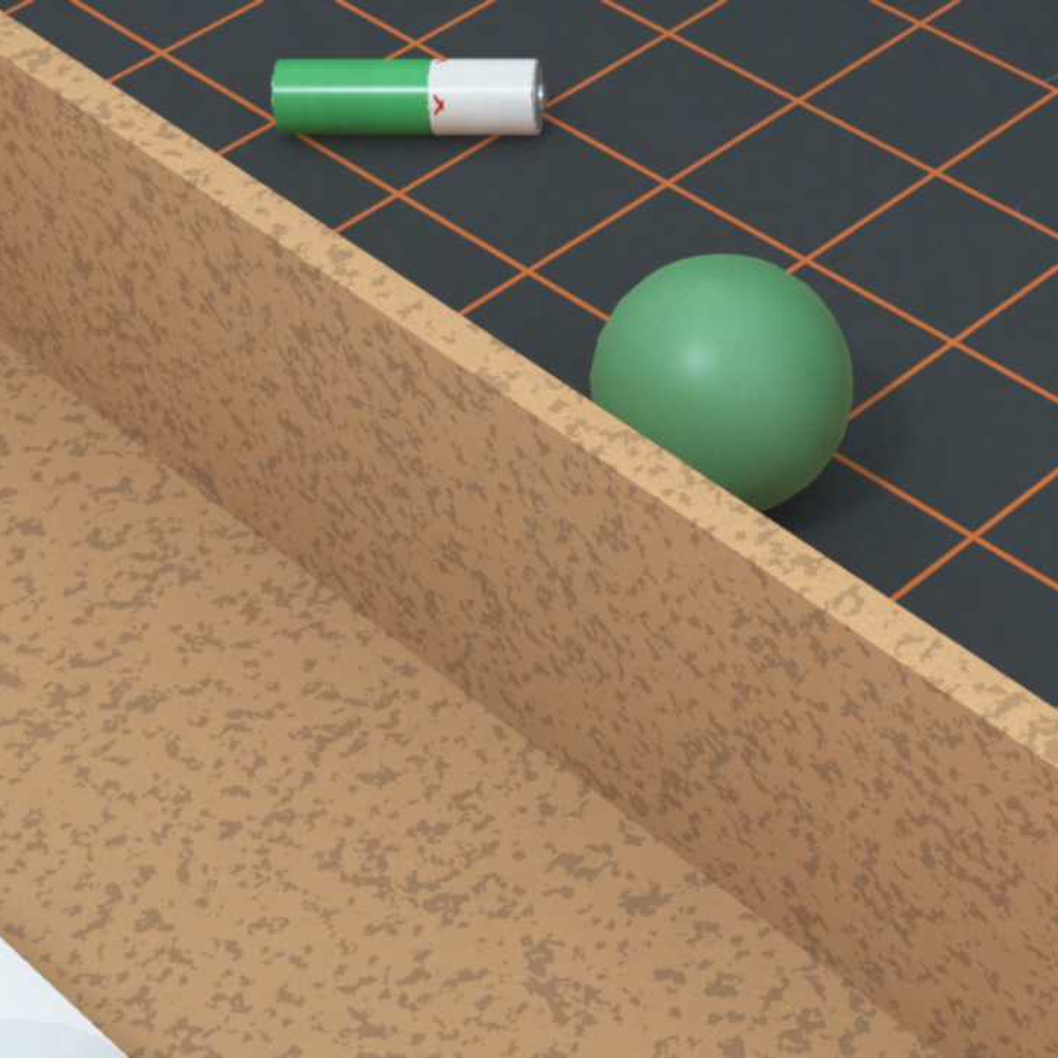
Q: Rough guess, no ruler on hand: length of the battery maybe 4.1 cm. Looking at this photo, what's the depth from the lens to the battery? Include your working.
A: Physical size ≈ 5.2 cm
Edge pixels: (272, 96), (545, 96)
Size in the image = 545 − 272 = 273 px
Focal length ≈ 3050 px
Depth = focal length × physical size / size in the image = 3050 × 5.2 / 273 = 58.1 cm
